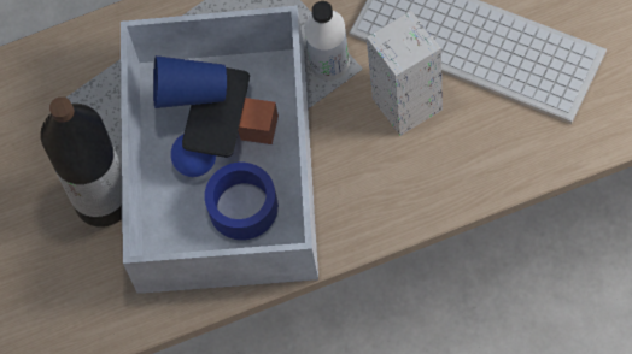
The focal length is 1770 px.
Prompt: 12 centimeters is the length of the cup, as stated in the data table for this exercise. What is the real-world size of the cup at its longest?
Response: 12 centimeters

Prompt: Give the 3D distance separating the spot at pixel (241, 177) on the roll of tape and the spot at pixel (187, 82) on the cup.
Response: 19 centimeters

